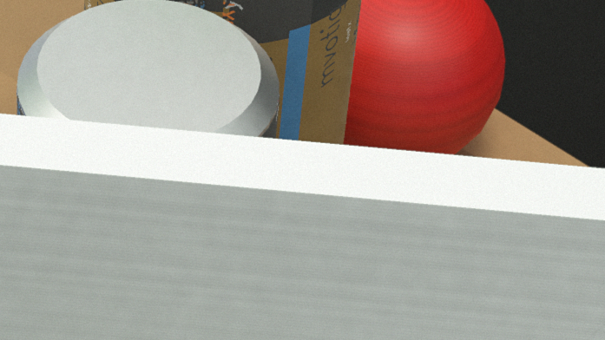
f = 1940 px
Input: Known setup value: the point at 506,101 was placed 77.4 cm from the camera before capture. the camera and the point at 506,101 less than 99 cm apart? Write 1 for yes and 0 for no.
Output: 1
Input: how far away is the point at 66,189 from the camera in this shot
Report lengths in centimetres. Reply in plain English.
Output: It's 26.6 cm away.
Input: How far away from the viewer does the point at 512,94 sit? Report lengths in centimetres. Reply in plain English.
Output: Depth: 77 cm.
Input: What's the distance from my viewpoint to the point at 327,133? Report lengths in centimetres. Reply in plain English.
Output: 40.8 cm from the camera.
